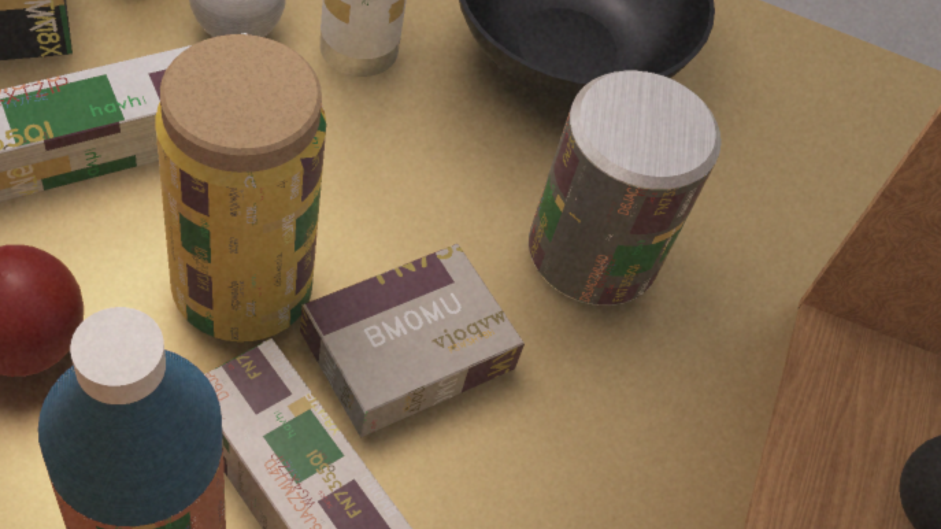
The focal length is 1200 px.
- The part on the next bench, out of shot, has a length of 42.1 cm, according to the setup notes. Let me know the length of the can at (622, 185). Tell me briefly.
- around 12.5 cm
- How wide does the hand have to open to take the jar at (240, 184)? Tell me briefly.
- I'd say 6.9 cm.
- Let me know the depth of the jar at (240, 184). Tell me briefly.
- Approximately 50 cm.
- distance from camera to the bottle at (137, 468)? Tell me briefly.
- The camera is 41.7 cm from the bottle at (137, 468).
